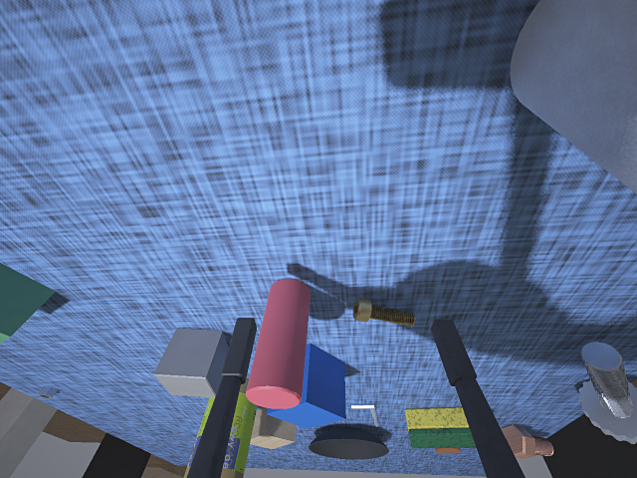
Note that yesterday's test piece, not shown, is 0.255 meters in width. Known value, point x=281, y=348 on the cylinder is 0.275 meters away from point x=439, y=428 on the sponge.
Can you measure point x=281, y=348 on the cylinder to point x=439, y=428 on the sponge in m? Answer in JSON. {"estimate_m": 0.275}
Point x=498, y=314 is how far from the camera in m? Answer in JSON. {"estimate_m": 0.195}
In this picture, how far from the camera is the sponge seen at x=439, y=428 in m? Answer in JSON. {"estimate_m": 0.303}
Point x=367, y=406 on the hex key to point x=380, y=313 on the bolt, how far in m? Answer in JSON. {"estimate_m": 0.202}
